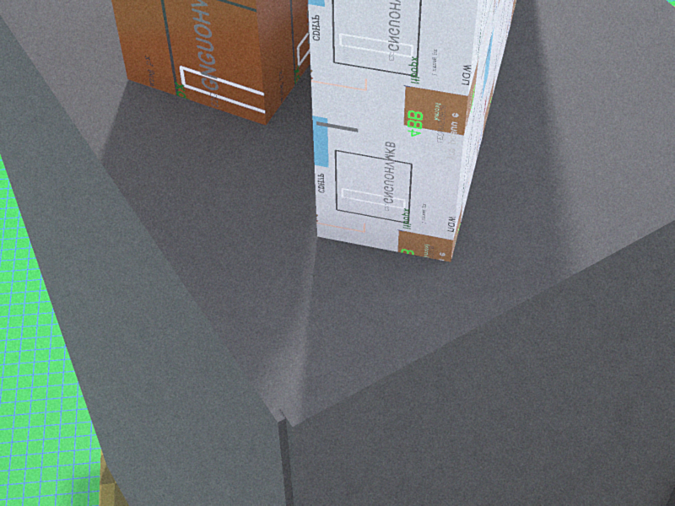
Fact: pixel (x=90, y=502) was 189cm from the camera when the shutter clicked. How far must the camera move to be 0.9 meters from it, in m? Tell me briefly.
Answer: It works out to 0.99 meters.
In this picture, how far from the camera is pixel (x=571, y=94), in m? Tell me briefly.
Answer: 0.531 meters from the camera.
